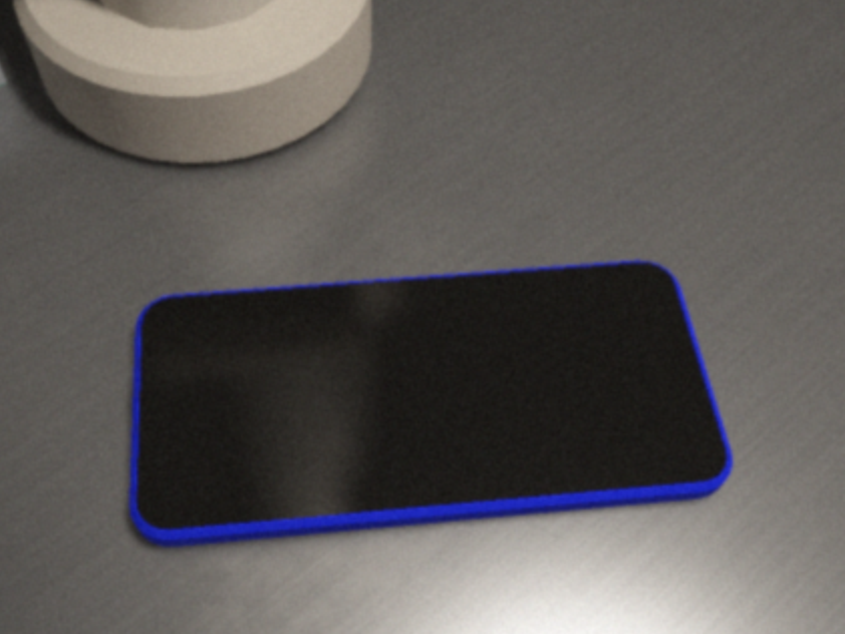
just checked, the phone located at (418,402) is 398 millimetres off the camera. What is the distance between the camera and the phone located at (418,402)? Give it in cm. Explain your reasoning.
Depth ≈ 39.8 cm (your figure)
No estimate is needed, so the answer is 39.8 cm.
